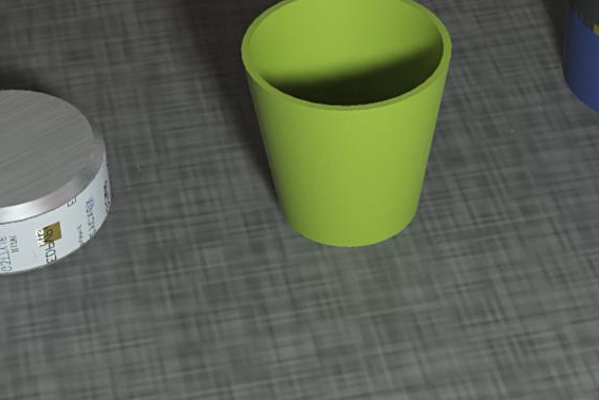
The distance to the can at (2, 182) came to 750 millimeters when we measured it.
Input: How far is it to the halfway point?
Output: 375 millimeters
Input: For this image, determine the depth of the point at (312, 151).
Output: approximately 728 millimeters
